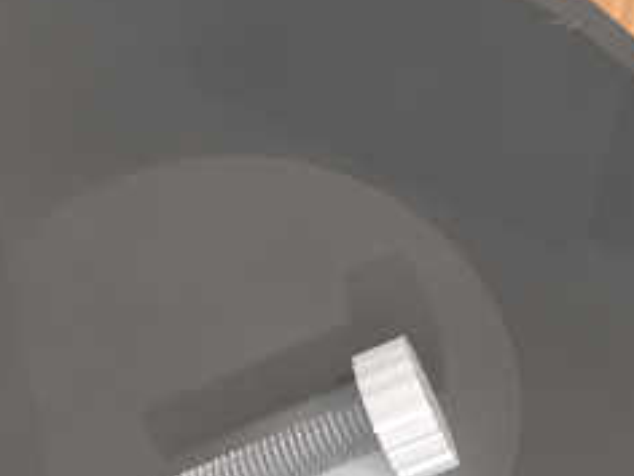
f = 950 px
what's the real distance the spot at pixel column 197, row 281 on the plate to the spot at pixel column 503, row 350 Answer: 4.6 centimetres
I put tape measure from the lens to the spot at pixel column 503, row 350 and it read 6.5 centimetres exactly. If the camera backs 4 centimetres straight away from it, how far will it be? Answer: 10.5 centimetres
